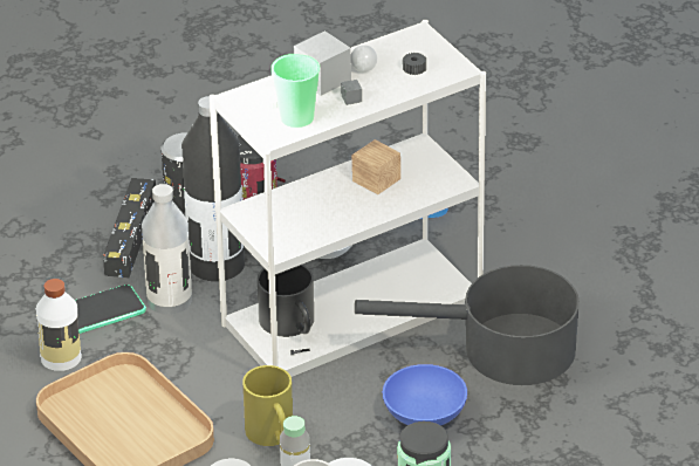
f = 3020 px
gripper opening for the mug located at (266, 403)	7 cm.
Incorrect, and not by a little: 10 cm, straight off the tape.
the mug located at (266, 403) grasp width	10 cm.
